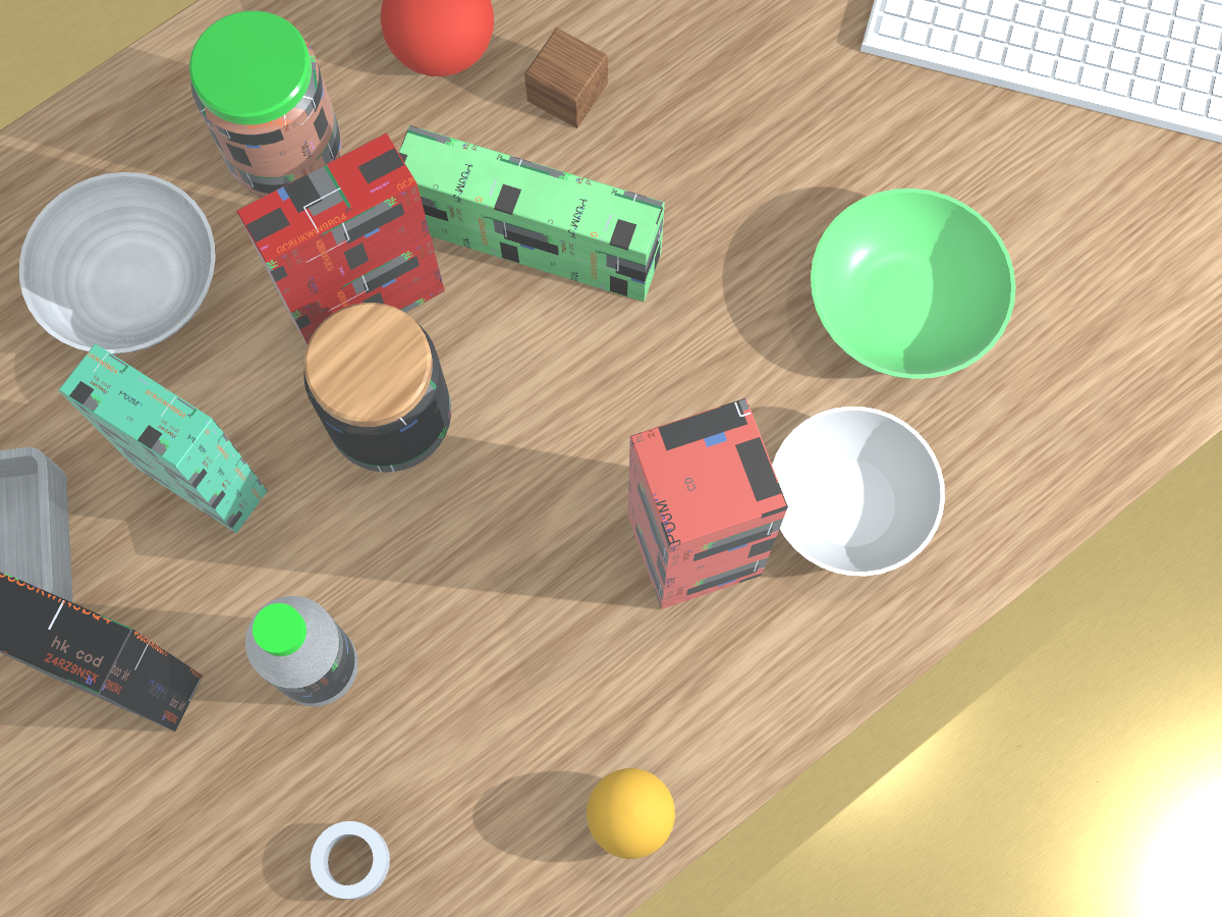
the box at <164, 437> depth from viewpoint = 39.1 in
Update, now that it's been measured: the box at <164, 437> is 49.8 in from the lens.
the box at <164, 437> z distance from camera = 49.8 in
